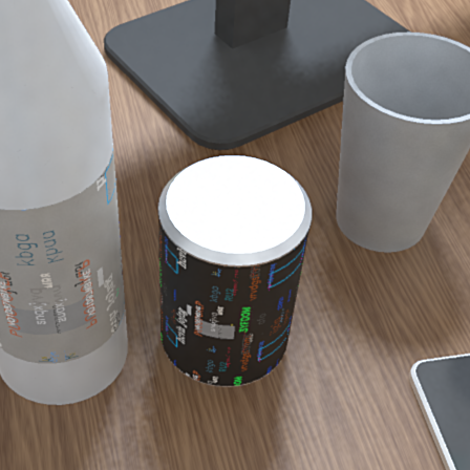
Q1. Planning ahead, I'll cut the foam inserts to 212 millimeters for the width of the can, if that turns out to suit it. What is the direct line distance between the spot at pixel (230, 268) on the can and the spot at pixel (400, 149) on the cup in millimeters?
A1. About 138 millimeters.

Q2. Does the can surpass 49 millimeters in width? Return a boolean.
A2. true

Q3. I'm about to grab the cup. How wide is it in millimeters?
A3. The cup: about 74 millimeters.

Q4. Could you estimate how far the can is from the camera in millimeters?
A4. Somewhere near 370 millimeters.

